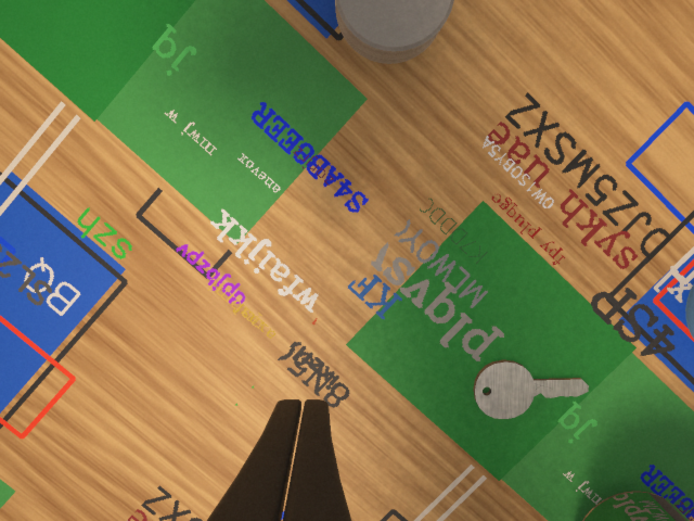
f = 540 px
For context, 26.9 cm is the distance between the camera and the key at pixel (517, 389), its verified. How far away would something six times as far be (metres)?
That comes to 1.614 m.
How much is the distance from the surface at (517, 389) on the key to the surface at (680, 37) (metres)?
0.179 m
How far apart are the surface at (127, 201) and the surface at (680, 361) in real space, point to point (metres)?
0.282 m
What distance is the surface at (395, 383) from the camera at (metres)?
The camera is 0.272 m from the surface at (395, 383).
